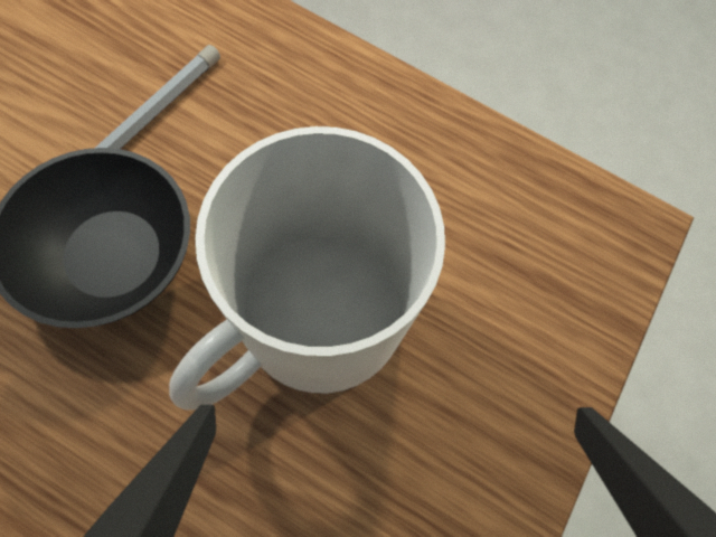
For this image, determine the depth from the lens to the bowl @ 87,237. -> Around 30.3 centimetres.
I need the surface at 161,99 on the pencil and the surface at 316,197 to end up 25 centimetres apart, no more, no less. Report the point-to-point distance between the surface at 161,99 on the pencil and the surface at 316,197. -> It comes to 13.8 centimetres.
